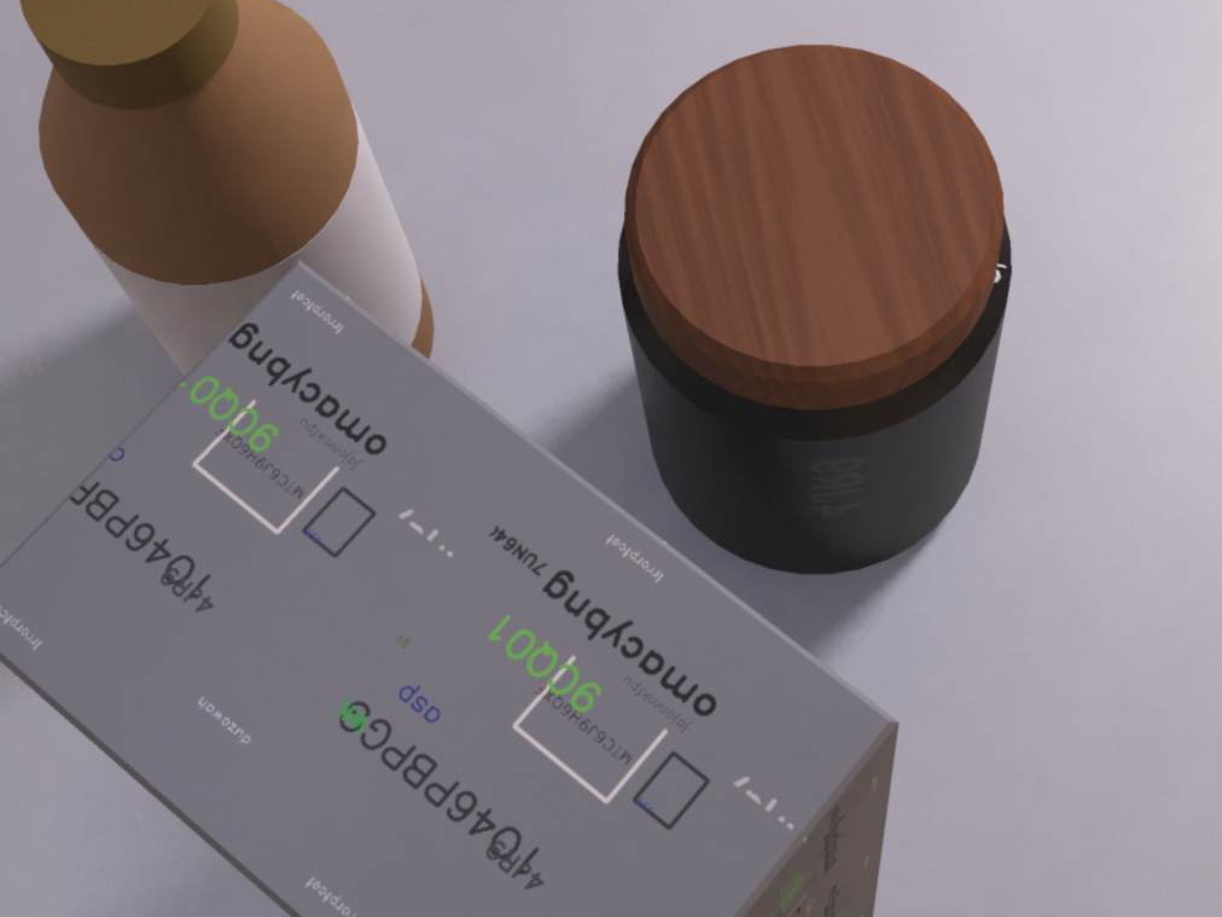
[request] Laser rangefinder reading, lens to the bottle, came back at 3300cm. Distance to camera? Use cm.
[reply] Roughly 34cm. The 3300cm figure must have the wrong number or unit.
